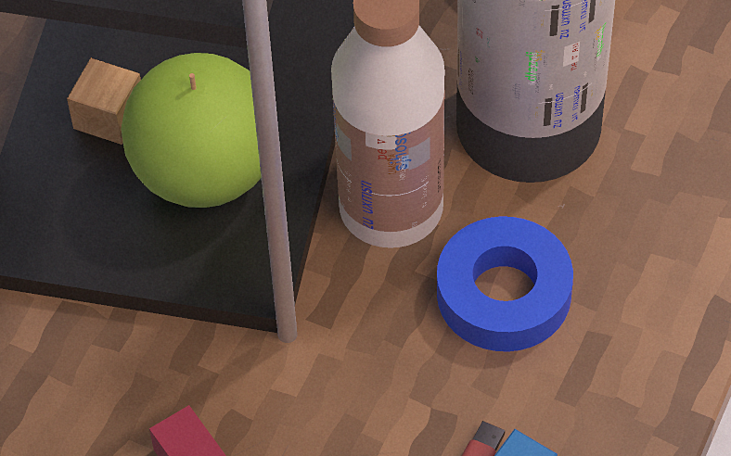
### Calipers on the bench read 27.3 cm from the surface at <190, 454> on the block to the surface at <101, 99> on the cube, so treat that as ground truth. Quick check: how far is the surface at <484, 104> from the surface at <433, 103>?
9.5 cm.

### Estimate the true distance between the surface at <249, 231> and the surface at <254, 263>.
2.7 cm.

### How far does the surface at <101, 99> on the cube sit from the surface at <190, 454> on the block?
27.3 cm.

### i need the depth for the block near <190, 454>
152.3 cm.

